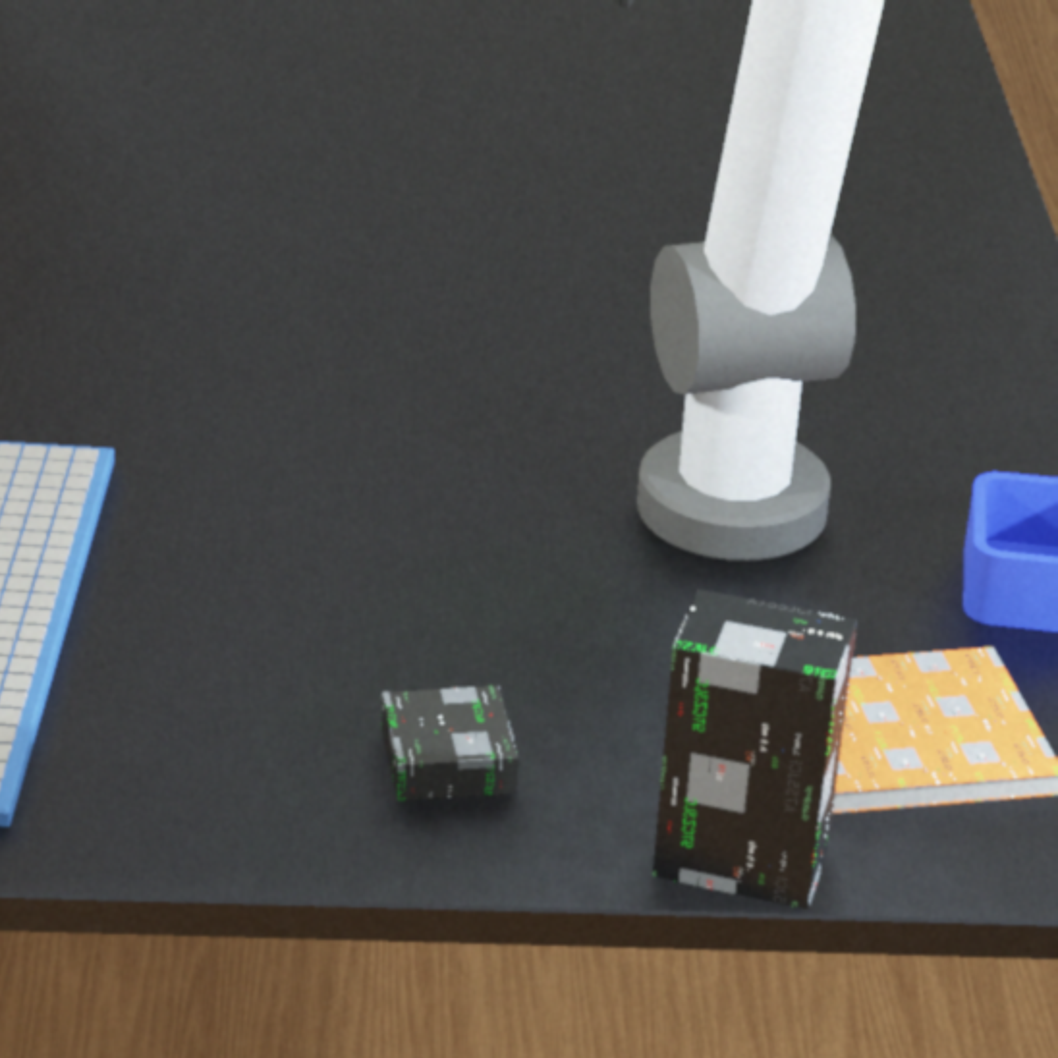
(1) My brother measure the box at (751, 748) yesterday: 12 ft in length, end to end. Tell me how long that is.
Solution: 12 ft can't be right. It looks like about 0.6 ft.
